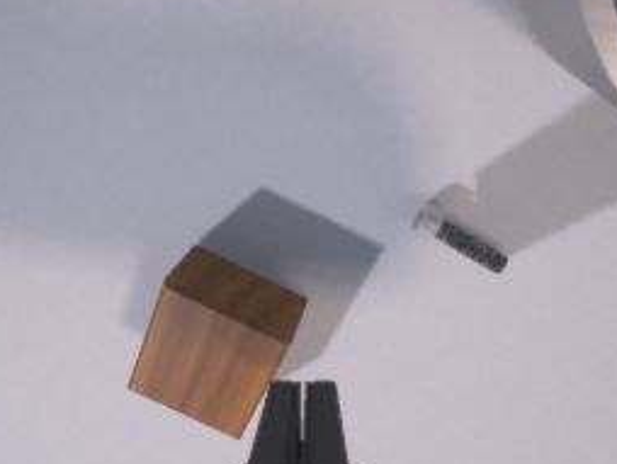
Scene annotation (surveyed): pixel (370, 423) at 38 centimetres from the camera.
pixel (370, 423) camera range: 38 centimetres
